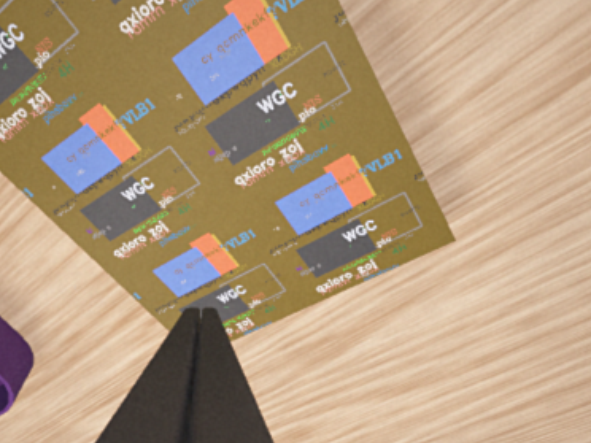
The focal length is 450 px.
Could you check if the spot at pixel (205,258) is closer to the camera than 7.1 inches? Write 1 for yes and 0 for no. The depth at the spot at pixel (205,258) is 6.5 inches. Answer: 1
